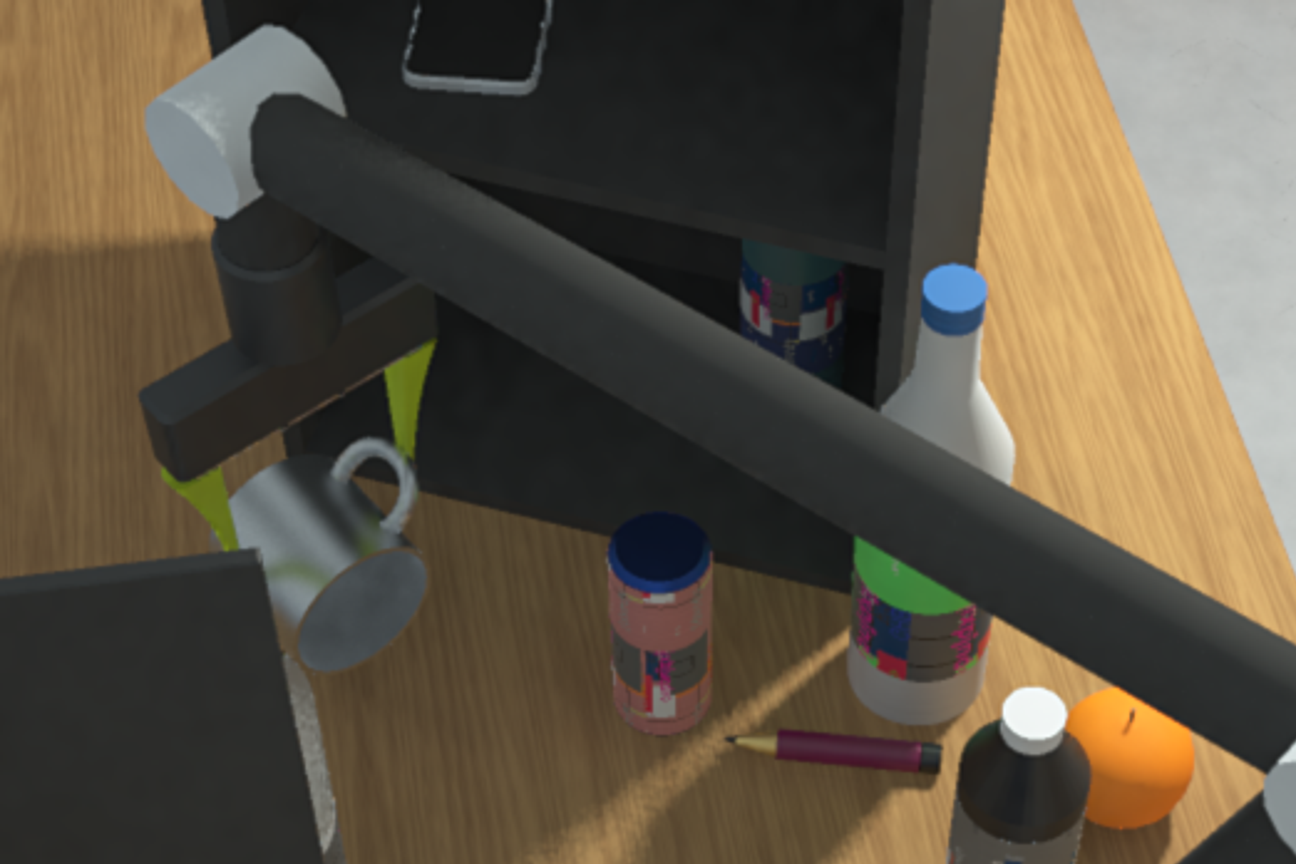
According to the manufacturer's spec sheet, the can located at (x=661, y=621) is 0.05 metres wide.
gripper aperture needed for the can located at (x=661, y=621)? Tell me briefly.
From what you told me, 0.05 metres.
